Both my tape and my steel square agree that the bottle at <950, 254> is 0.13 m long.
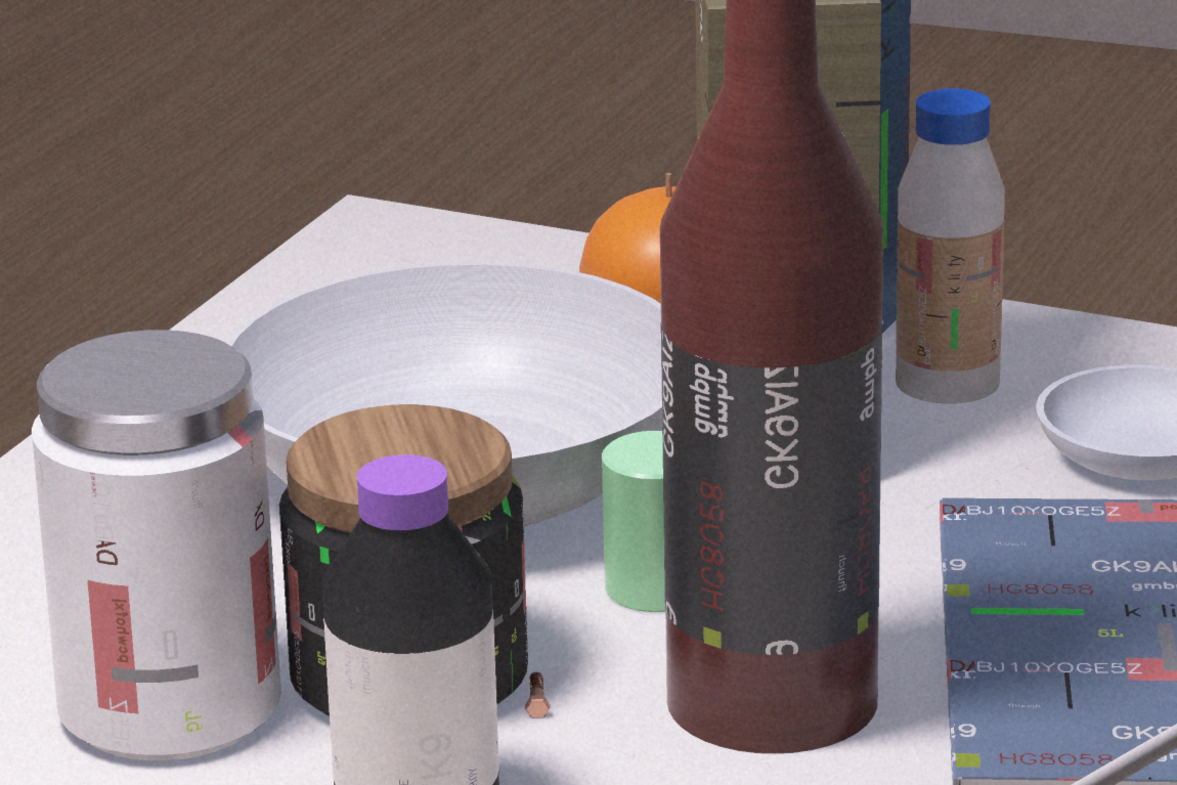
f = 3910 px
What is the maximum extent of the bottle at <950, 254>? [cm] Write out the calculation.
Physical size = 13.0 cm (from the question)
Answer: 13.0 cm
